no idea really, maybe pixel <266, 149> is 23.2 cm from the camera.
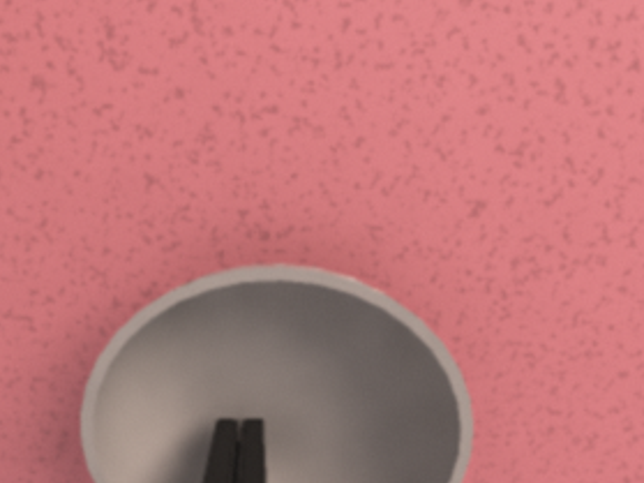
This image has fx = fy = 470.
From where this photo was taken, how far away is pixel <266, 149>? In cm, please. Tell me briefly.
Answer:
Close to 11.8 cm.
